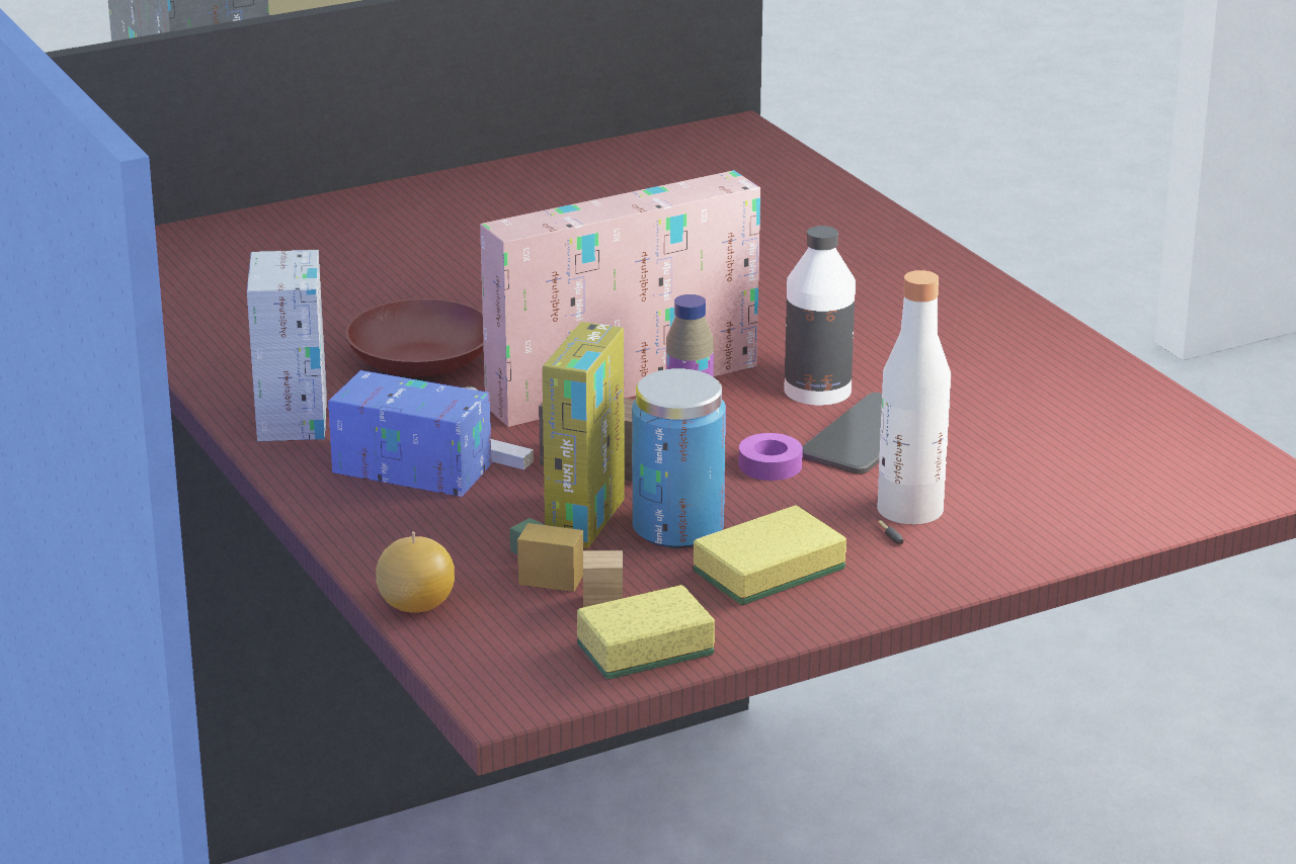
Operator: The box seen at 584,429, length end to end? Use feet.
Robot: ~0.7ft
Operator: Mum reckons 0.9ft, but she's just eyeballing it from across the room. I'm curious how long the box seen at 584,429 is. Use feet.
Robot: ~0.7ft
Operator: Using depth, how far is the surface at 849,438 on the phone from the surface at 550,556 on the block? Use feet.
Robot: ~1.3ft
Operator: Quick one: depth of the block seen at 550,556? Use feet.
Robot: ~8.1ft
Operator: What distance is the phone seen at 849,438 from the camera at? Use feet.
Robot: ~8.9ft
